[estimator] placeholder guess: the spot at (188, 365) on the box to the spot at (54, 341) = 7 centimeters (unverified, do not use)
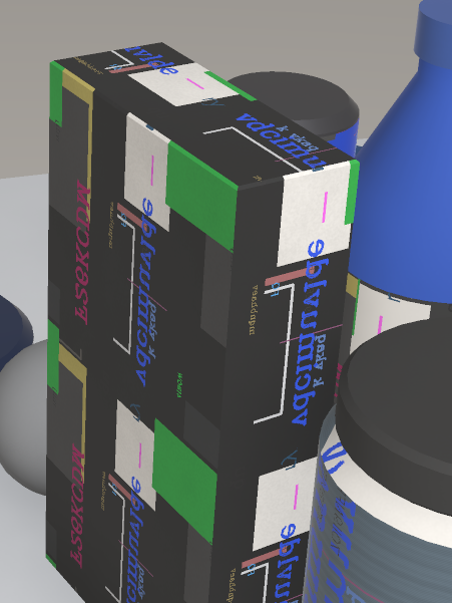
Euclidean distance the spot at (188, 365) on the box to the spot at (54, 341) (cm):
8
